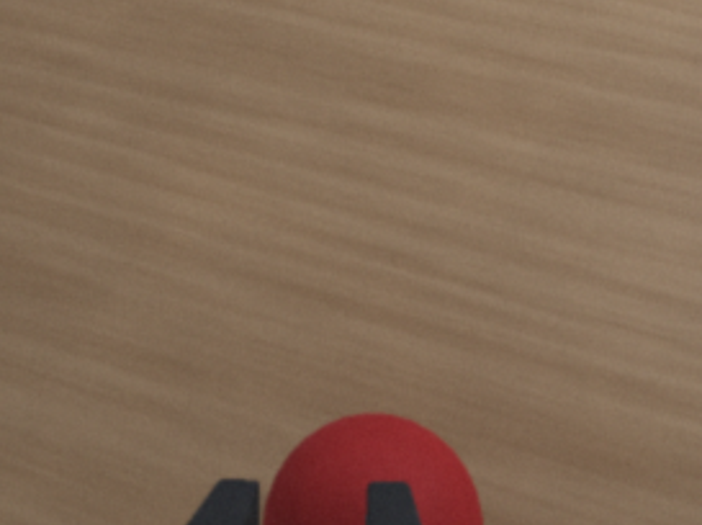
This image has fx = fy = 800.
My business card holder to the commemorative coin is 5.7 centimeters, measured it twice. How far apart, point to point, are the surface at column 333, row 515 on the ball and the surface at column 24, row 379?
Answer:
10.2 centimeters
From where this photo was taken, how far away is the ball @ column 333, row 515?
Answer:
14.3 centimeters
